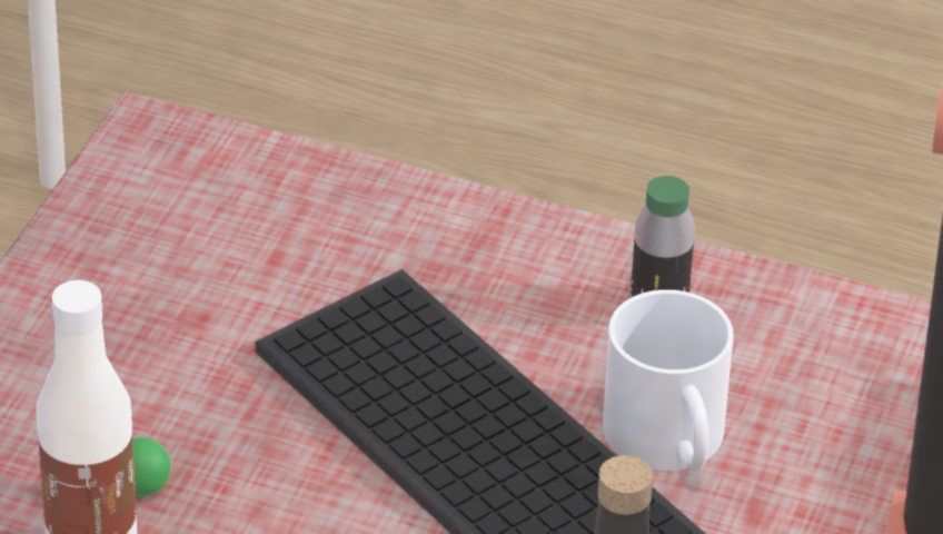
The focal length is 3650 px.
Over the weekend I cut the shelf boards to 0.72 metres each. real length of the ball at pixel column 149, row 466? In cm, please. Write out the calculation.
Depth ≈ 244.1 cm
Edge pixels: (151, 439), (153, 493)
Size in pixels = √((153 - 151)² + (493 - 439)²) = 54 px
Actual size = depth × size in pixels / focal length = 244.1 × 54 / 3650 = 3.6 cm
